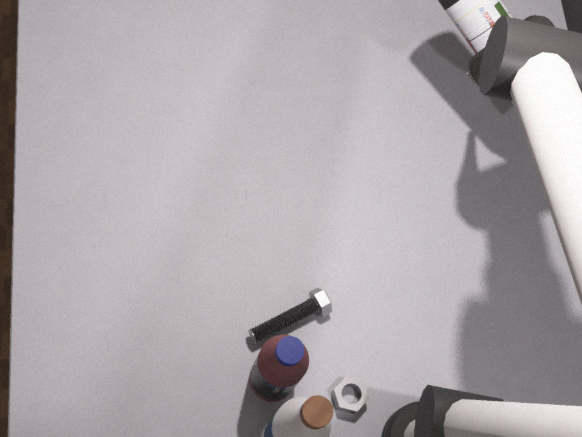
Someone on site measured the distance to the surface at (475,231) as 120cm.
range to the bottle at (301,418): 85.4cm
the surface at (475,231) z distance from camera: 120cm
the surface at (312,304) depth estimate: 110.4cm
